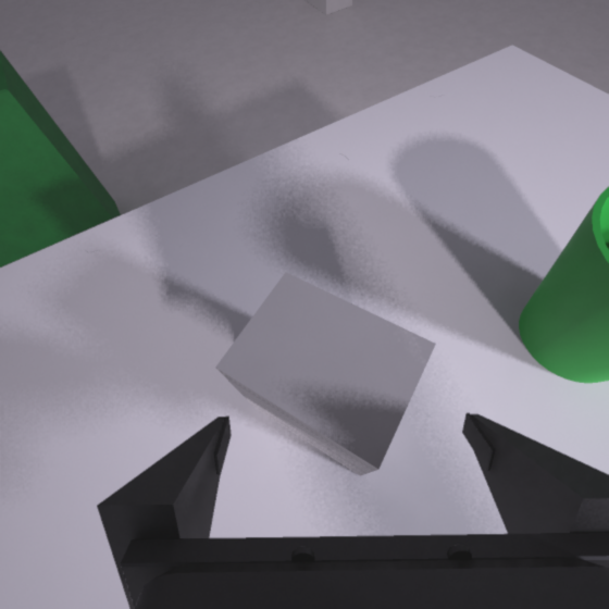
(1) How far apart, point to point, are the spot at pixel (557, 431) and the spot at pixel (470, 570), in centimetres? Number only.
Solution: 15.8
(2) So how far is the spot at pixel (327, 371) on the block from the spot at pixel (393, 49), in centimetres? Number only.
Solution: 228.7
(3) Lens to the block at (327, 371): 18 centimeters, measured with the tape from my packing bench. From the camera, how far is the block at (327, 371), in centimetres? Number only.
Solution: 18
